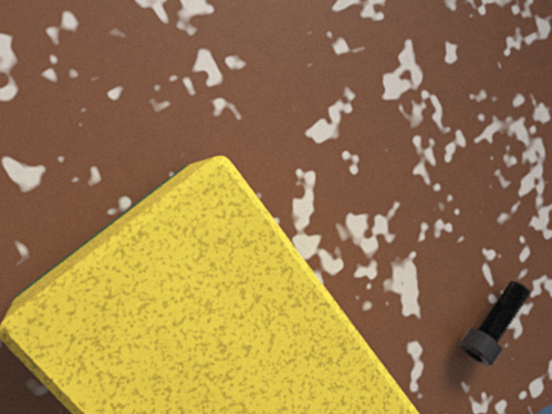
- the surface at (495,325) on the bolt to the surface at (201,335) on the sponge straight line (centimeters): 10.9
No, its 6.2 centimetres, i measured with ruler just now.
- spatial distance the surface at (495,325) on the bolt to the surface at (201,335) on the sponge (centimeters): 6.2
